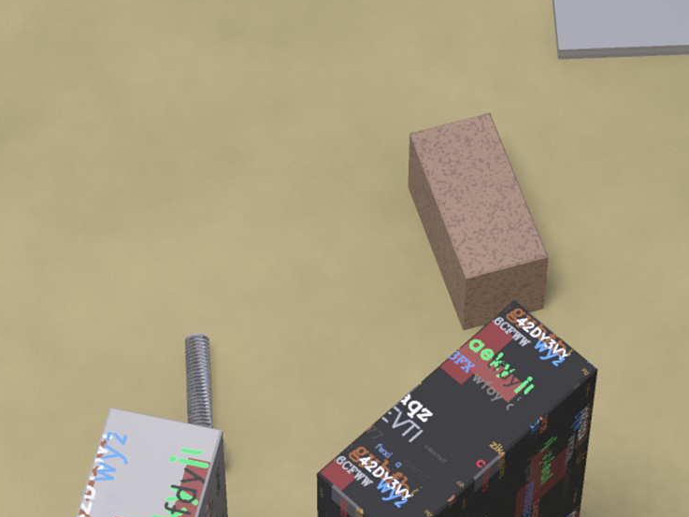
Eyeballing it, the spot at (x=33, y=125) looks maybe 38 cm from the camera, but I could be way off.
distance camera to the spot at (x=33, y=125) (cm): 141
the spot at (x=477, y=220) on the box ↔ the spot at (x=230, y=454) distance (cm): 13
